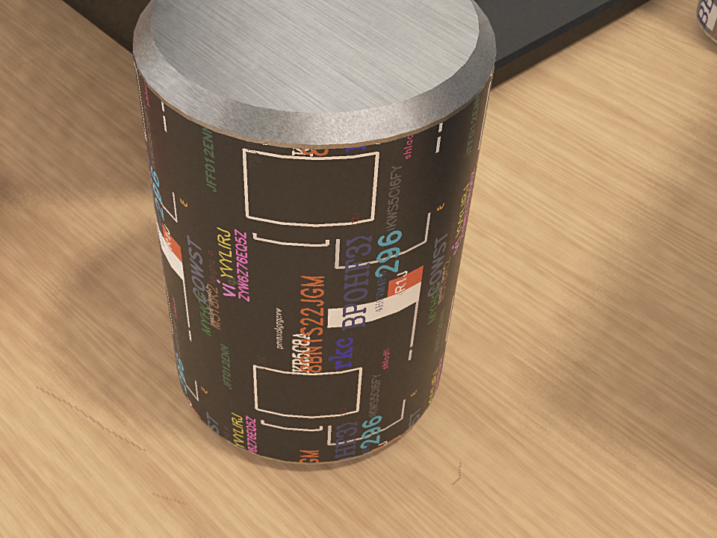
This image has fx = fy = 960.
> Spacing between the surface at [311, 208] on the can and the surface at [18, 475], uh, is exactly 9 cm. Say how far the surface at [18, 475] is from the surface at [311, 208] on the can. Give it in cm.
9 centimetres
